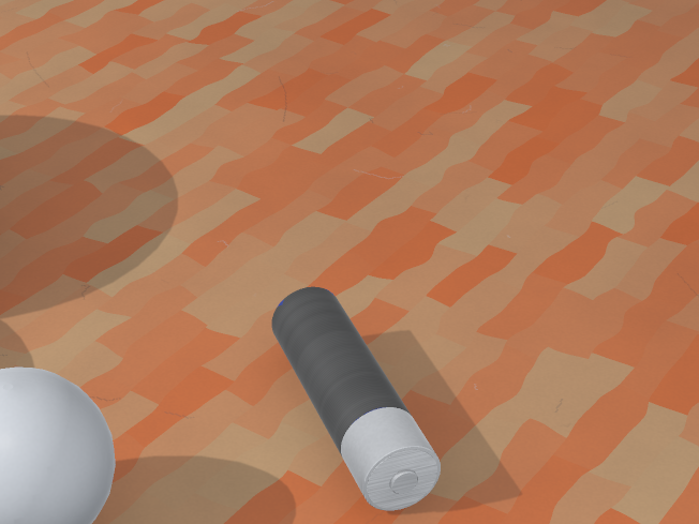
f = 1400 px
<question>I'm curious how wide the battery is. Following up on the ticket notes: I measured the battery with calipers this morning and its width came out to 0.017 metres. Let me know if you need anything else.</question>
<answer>0.017 metres</answer>
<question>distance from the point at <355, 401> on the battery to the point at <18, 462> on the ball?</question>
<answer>0.077 metres</answer>
